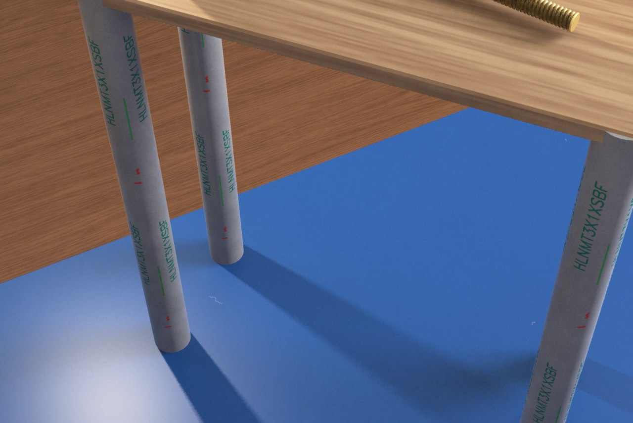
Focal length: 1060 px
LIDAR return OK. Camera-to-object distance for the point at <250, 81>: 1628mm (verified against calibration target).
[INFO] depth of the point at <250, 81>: 1628mm
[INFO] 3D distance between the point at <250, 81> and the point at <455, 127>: 1074mm
